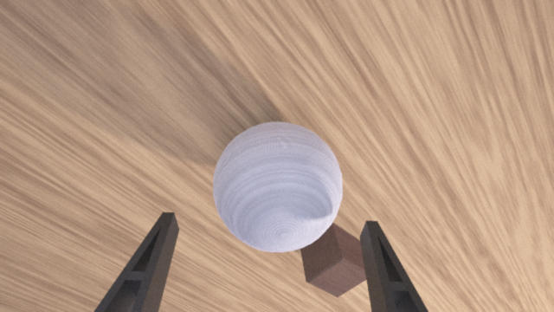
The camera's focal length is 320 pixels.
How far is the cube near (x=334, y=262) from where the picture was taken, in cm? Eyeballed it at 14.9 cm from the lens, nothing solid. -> 18.1
